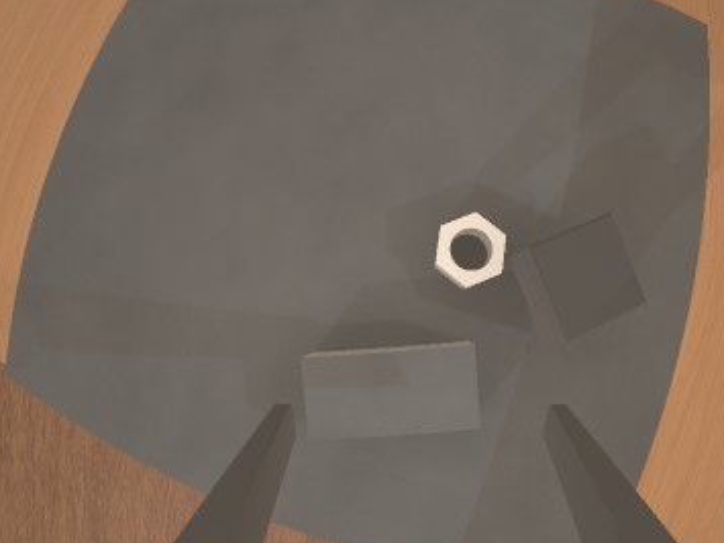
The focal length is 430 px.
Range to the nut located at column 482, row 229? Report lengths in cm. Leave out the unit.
20.2

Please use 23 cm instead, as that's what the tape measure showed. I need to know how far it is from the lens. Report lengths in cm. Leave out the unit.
23

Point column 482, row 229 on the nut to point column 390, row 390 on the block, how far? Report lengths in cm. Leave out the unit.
10

